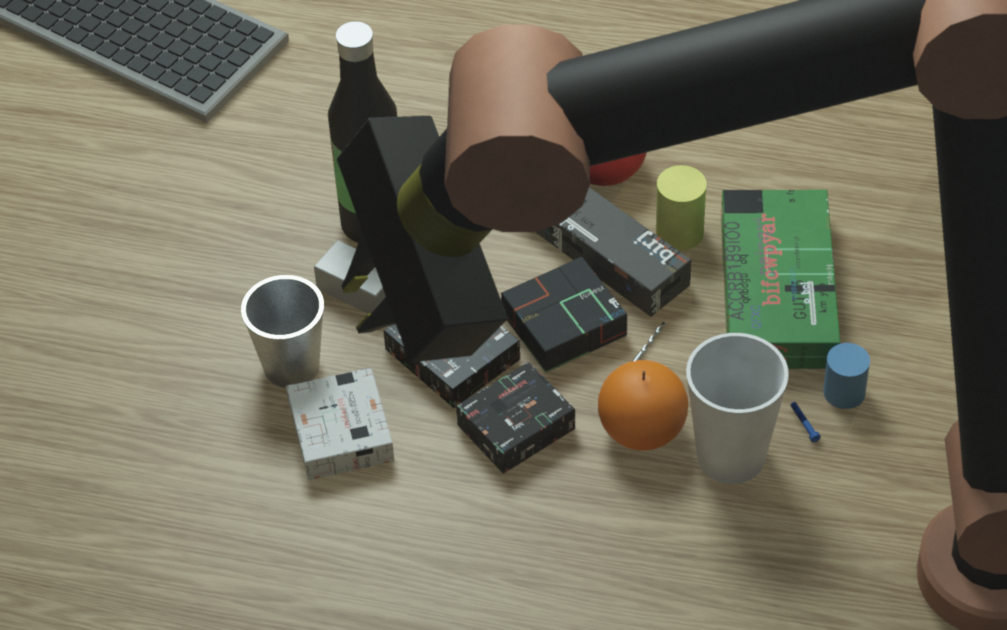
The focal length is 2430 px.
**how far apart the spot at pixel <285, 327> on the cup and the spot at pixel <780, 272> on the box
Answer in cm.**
Approximately 43 cm.

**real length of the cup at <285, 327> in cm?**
Approximately 9 cm.

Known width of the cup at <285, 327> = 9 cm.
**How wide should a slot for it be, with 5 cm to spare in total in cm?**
14 cm.

